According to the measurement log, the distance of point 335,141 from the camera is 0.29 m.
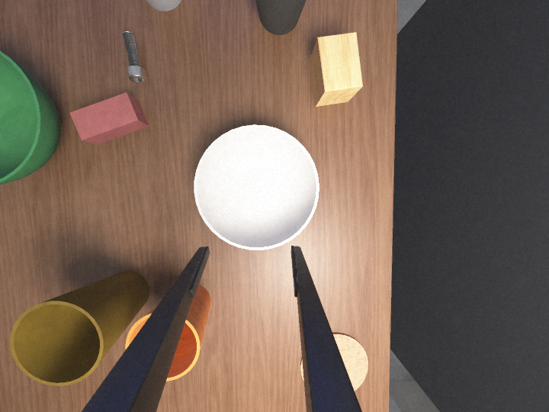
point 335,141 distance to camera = 0.29 m
